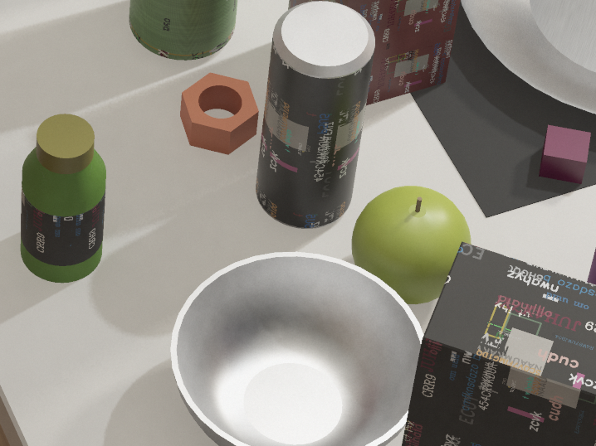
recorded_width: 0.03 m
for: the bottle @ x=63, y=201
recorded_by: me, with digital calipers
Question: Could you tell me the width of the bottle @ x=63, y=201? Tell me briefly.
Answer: The width across the bottle @ x=63, y=201 works out to 0.03 m.

